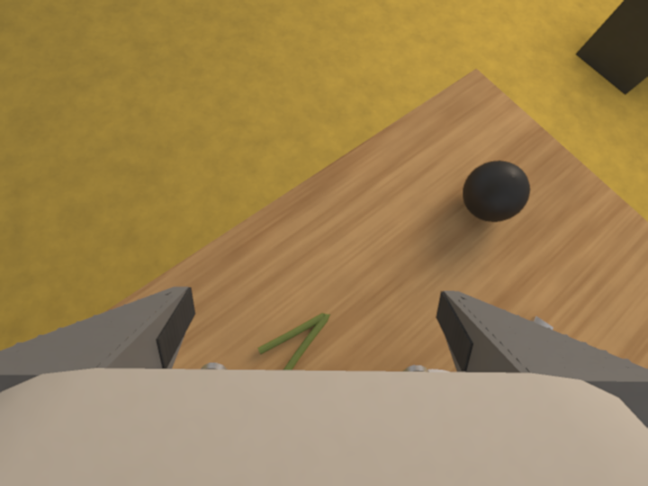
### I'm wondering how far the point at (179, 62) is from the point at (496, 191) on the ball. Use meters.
Roughly 1.28 m.

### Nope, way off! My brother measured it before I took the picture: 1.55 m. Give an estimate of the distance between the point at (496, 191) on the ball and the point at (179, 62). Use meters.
1.55 m.

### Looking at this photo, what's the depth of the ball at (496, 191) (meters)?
Roughly 0.26 m.

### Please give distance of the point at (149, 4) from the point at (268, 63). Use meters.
Roughly 0.6 m.

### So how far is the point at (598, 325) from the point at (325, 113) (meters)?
Roughly 1.31 m.

